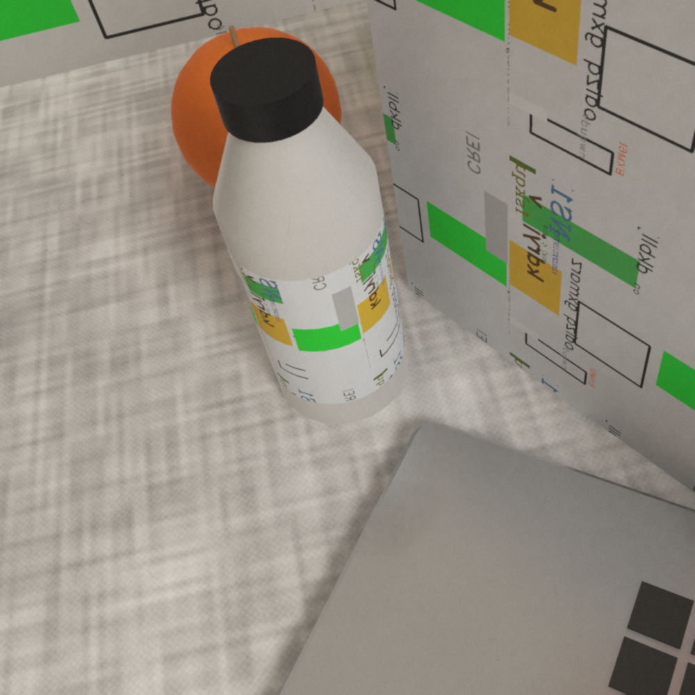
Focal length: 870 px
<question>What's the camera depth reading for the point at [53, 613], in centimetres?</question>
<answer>31.2</answer>
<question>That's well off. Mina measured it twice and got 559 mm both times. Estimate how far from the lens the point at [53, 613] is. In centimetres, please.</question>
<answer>55.9</answer>
